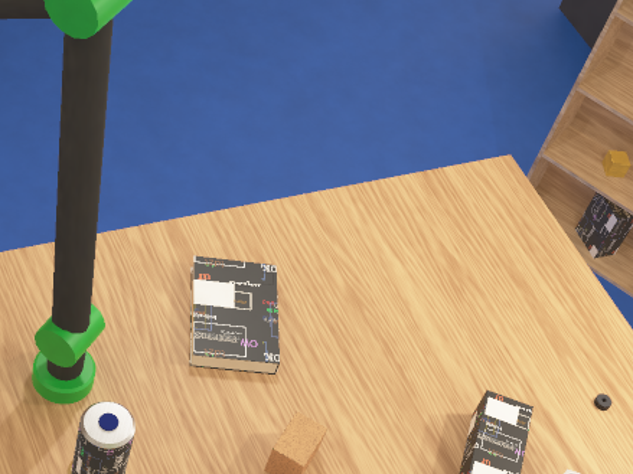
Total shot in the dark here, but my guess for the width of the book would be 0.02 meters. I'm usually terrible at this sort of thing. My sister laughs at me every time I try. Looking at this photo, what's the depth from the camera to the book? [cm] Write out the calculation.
Actual size: about 13.1 cm
Edge pixels: (191, 315), (277, 315)
Apparent size = 277 - 191 = 86 px
Focal length: about 1320 px
Depth = focal length * actual size / apparent size = 1320 * 13.1 / 86 = 201.1 cm
